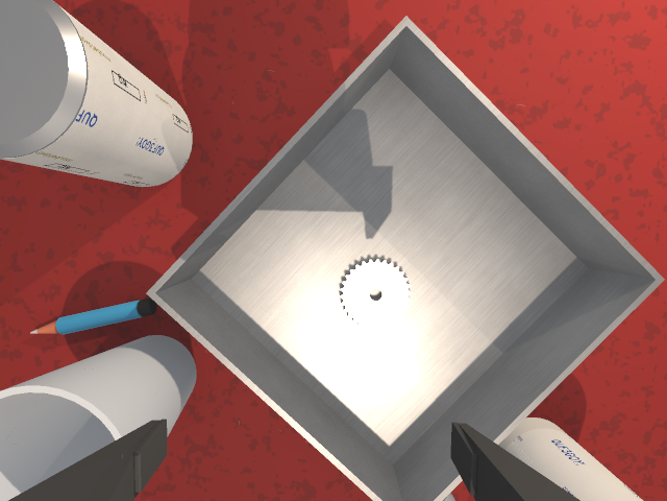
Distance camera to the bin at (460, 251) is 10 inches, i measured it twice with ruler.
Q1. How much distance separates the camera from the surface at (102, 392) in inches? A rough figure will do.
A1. About 6 inches

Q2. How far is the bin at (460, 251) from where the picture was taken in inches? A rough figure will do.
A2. 10 inches

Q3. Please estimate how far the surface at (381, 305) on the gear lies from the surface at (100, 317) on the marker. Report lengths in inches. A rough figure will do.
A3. About 7 inches

